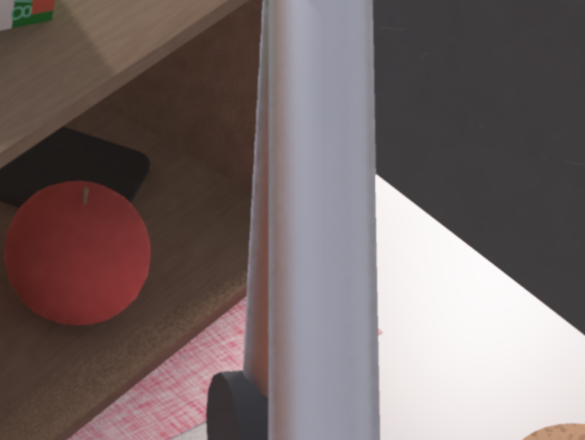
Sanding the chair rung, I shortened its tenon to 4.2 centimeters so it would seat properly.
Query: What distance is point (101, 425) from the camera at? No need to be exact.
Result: around 142 centimeters
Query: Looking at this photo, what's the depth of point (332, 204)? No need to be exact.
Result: around 101 centimeters
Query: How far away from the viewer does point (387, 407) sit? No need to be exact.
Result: around 146 centimeters
